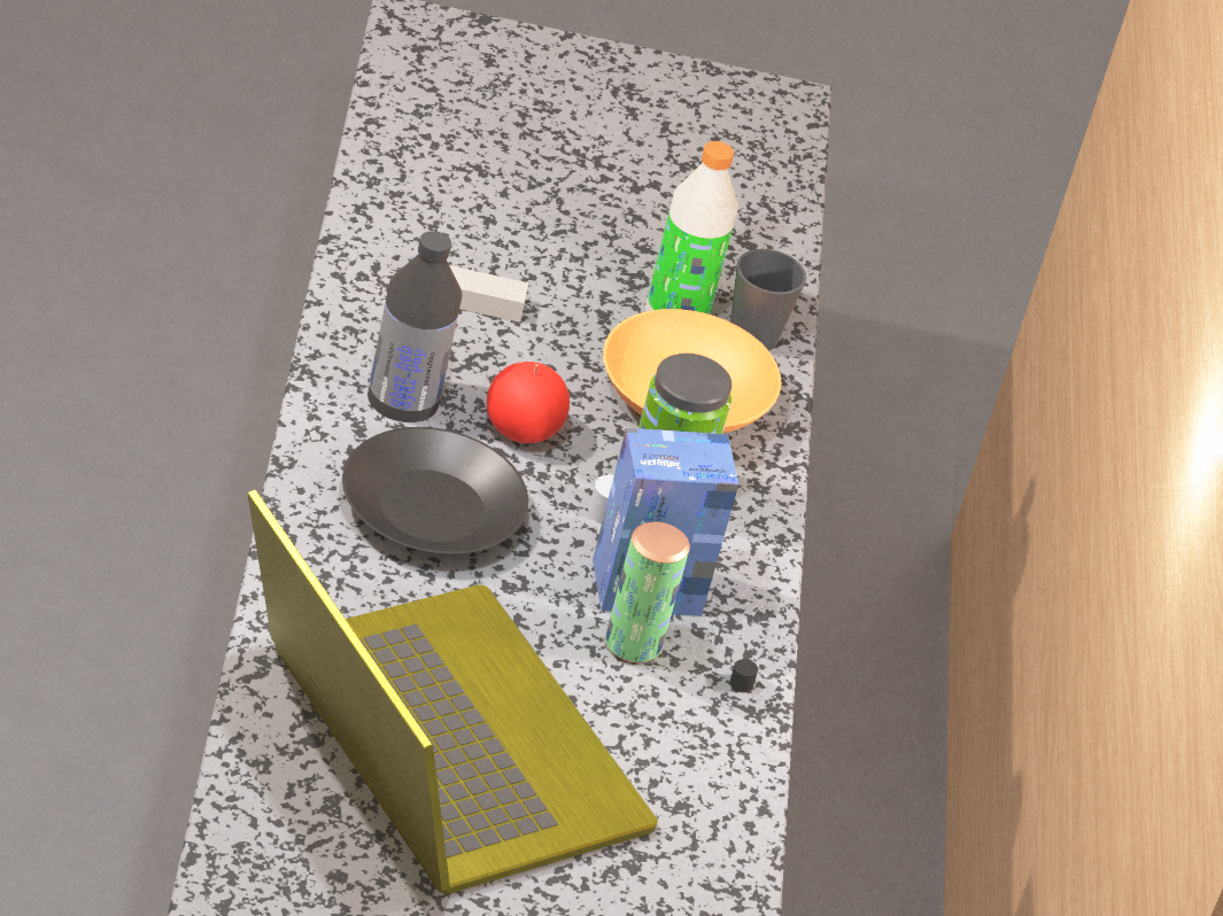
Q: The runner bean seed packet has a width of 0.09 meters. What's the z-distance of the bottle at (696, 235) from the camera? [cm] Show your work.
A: Actual span ≈ 6.5 cm
Endpoints: (666, 222), (729, 238)
Apparent span = √((729 − 666)² + (238 − 222)²) = 65 px
Focal length ≈ 3940 px
Distance = focal length × actual span / apparent span = 3940 × 6.5 / 65 = 394.0 cm
